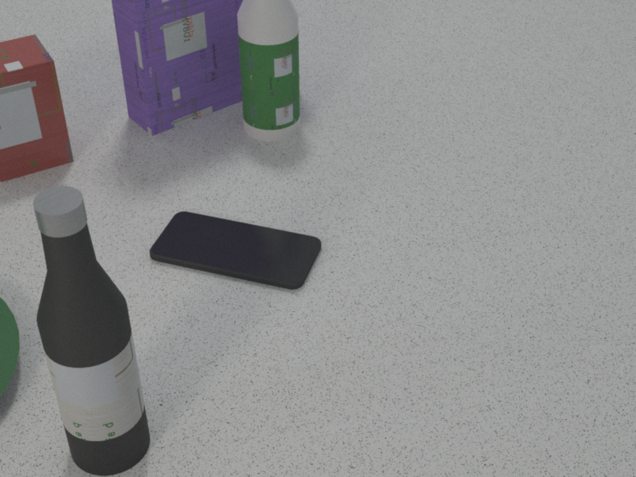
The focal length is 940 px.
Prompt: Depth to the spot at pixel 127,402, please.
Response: 66.5 centimetres

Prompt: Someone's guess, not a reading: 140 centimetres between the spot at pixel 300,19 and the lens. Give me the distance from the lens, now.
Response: 128.9 centimetres

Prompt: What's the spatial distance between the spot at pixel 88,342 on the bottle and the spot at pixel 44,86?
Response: 42.6 centimetres

